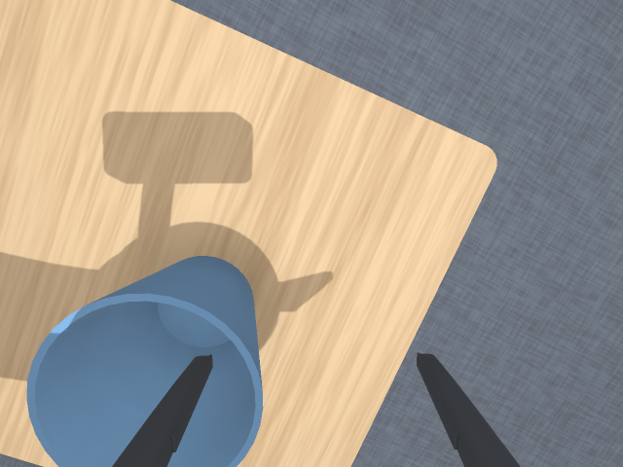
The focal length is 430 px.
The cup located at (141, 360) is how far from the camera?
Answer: approx. 238 millimeters
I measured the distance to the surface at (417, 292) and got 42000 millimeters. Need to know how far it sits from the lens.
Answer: It looks closer to 279 millimeters, so I'd double-check that 42000 millimeters.
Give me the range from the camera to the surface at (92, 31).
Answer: approx. 241 millimeters
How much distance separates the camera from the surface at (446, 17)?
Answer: approx. 247 millimeters
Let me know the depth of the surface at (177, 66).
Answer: approx. 246 millimeters
